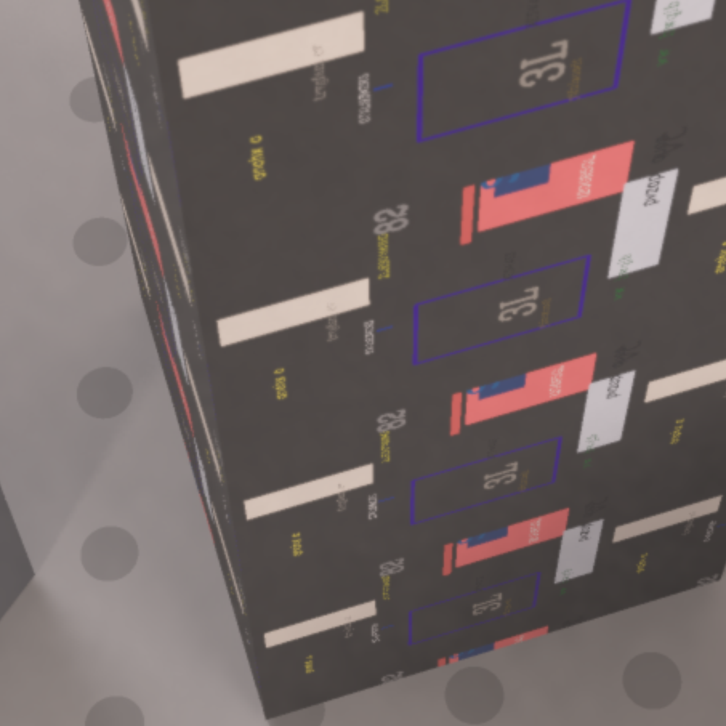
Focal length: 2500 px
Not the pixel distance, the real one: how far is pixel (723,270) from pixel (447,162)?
It comes to 5.5 centimeters.
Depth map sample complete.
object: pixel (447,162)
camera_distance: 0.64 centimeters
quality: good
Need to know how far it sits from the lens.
It looks closer to 23.4 centimeters, so I'd double-check that 0.64 centimeters.
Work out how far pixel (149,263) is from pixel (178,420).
Looks like 6.4 centimeters.
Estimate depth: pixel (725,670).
38.3 centimeters.
